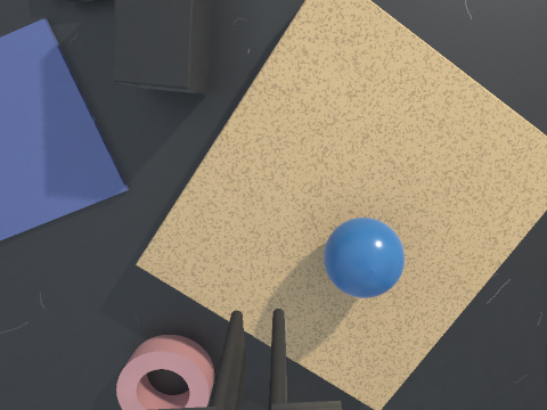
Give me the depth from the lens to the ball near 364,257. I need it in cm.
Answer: 18.3 centimeters
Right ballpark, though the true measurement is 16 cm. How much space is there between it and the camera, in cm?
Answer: 16 centimeters
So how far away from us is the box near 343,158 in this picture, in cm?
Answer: 18.6 centimeters
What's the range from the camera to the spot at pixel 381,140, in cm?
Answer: 18.3 centimeters
